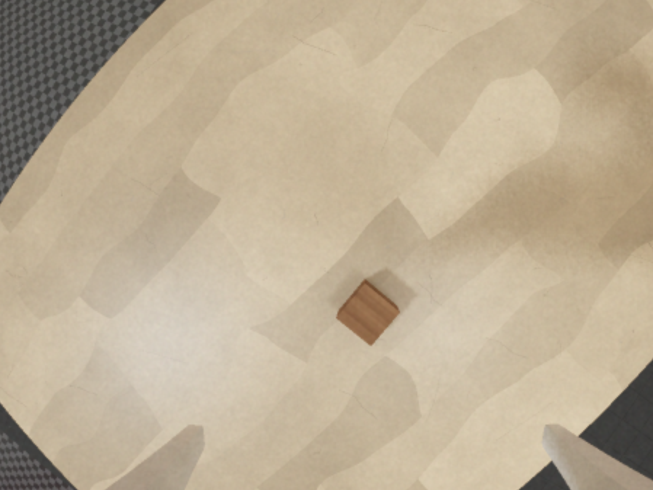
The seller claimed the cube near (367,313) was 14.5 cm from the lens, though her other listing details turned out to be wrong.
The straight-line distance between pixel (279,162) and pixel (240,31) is 9.2 cm.
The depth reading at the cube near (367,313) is 25.6 cm.
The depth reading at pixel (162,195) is 28.8 cm.
